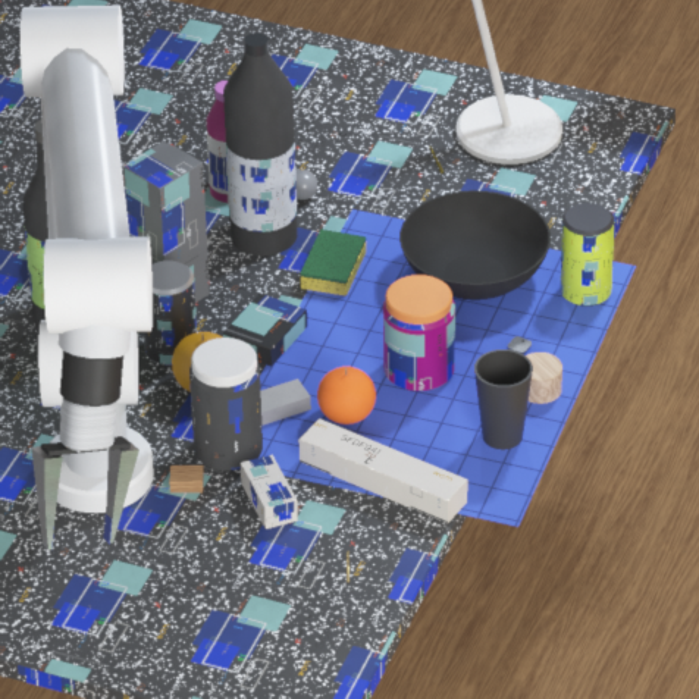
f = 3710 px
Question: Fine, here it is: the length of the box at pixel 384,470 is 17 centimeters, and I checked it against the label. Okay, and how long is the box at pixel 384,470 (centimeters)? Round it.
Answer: 17 centimeters

